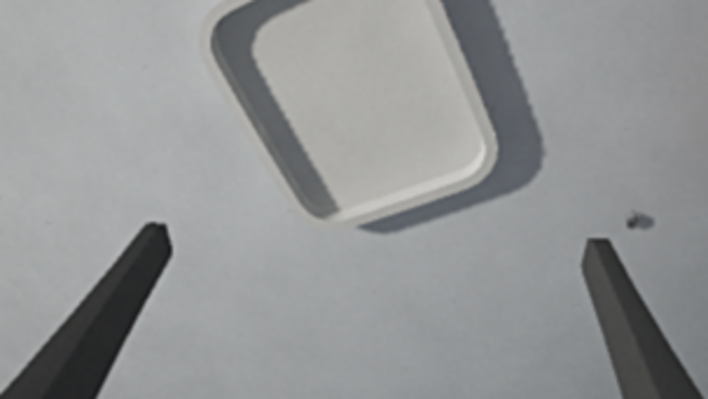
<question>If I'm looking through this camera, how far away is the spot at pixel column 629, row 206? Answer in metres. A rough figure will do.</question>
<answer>0.28 m.</answer>
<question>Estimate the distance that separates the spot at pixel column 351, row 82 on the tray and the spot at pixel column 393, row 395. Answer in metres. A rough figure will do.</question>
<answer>Estimated: 0.25 m.</answer>
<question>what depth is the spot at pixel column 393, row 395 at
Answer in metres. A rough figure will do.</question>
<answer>Around 0.4 m.</answer>
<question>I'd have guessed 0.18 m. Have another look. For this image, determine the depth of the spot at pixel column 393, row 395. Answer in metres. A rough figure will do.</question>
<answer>Approximately 0.4 m.</answer>
